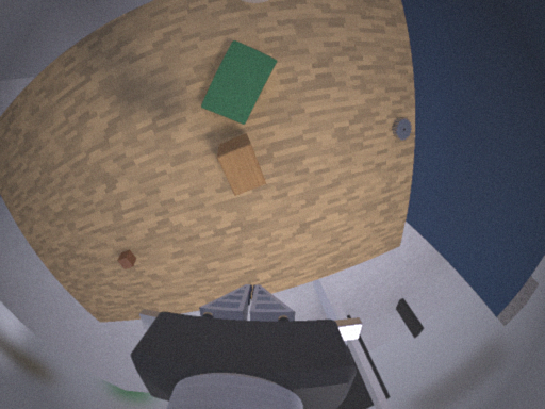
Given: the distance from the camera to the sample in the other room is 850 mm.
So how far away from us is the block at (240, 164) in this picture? 298 mm.
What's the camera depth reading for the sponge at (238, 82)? 278 mm.
